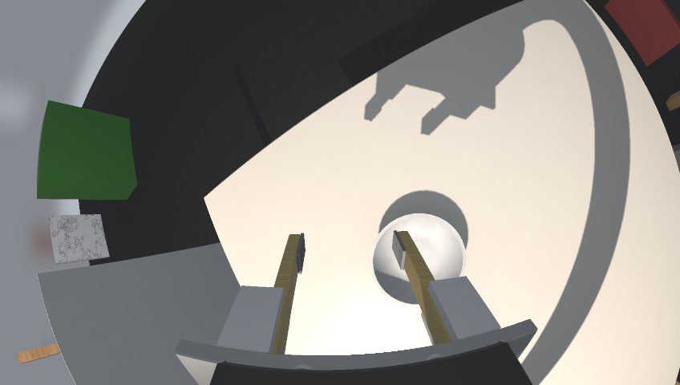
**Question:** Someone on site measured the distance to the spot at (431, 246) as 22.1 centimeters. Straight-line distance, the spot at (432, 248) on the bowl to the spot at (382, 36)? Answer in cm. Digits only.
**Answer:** 126.2

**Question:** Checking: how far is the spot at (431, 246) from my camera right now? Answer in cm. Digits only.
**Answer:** 22.1

